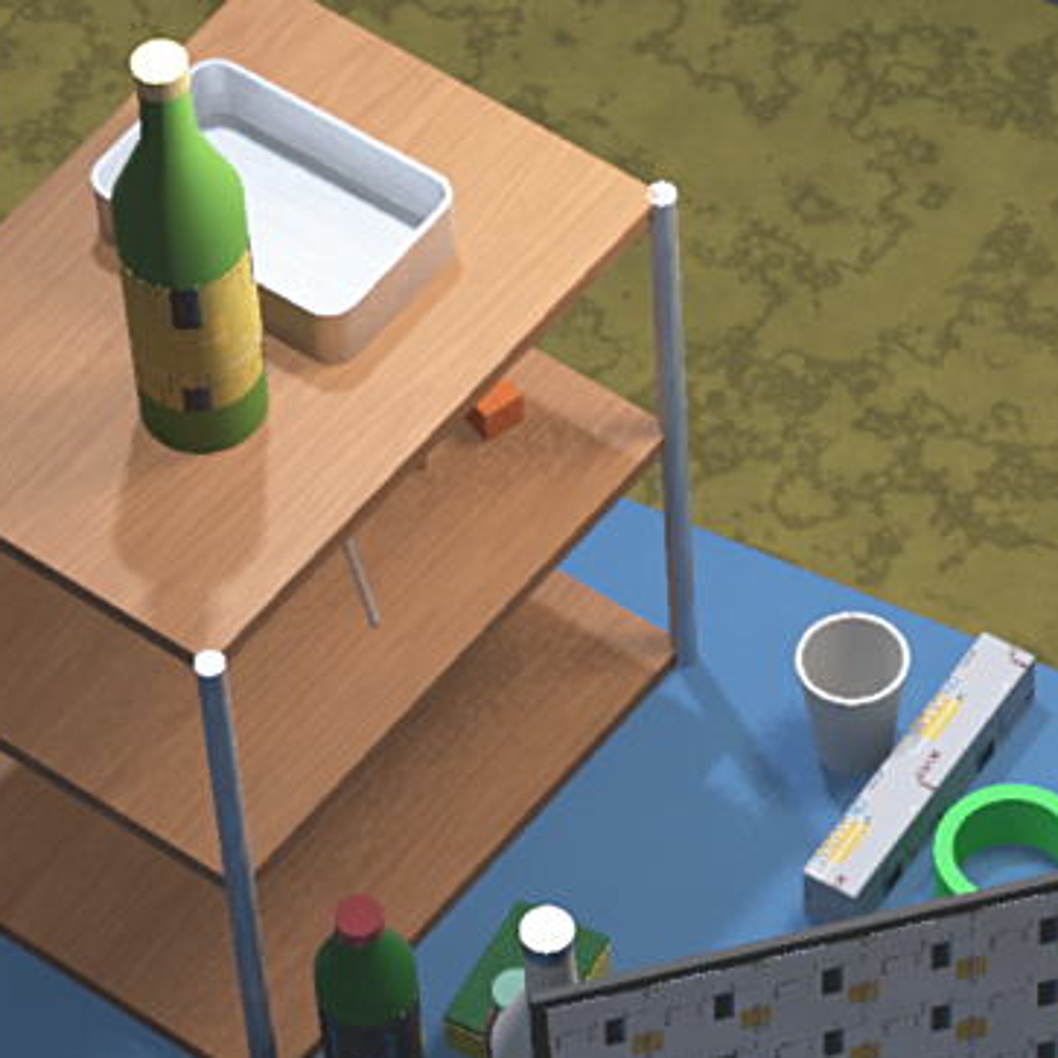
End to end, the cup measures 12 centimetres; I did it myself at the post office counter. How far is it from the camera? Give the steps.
Actual size ≈ 12.0 cm (given)
Edge pixels: (852, 613), (852, 773)
Size in pixels = 773 - 613 = 160 px
Focal length ≈ 7280 px
Distance = focal length · actual size / size in pixels = 7280 · 12.0 / 160 = 546.0 cm
